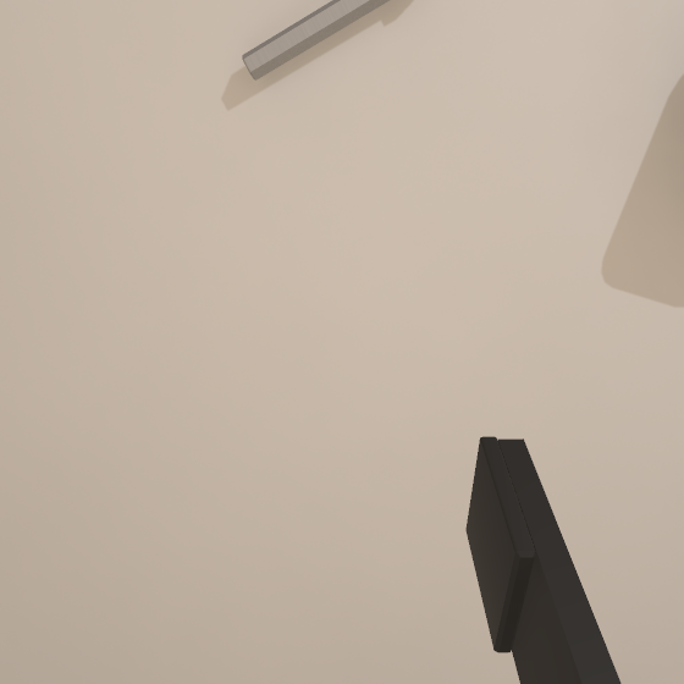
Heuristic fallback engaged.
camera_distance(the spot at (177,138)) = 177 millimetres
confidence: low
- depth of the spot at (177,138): 190 millimetres
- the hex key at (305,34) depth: 175 millimetres
